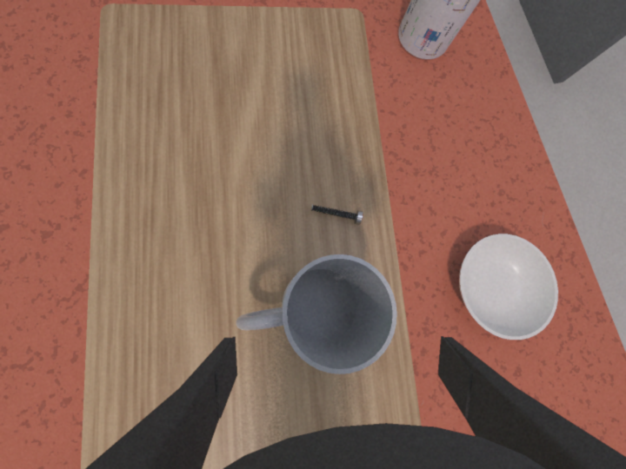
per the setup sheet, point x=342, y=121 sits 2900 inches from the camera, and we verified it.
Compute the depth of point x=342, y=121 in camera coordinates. It looks closer to 14 inches, so I'd double-check that 2900 inches.
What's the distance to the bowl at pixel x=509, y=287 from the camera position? ~13 inches
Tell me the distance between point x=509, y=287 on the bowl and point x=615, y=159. ~51 inches
